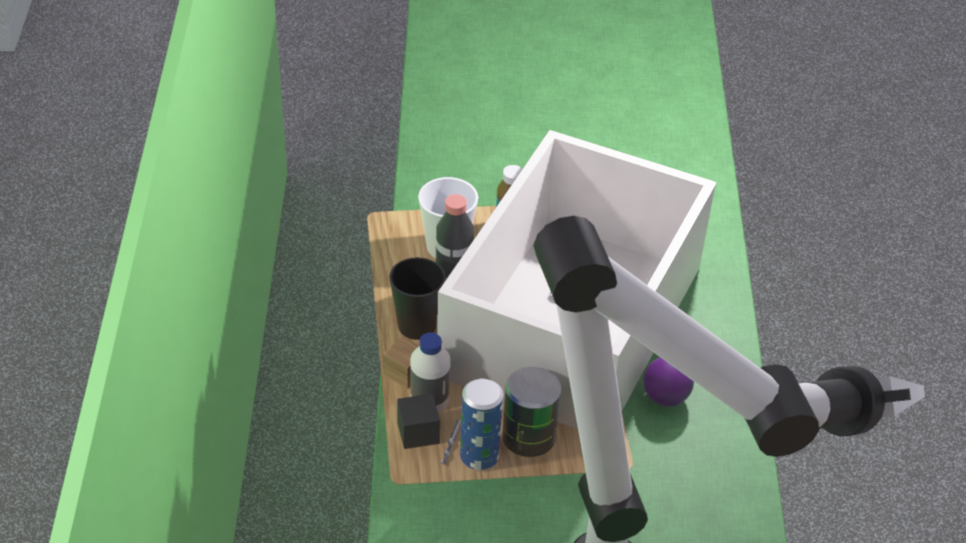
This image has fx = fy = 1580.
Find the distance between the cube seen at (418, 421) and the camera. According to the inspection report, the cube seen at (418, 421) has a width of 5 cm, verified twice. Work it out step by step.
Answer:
Actual size ~ 5.0 cm (from the question)
Edges: (397, 424), (439, 418)
Apparent size = sqrt((439 - 397)**2 + (424 - 418)**2) = 42 px
Depth = focal length * actual size / apparent size = 1580 * 5.0 / 42 = 188.1 cm
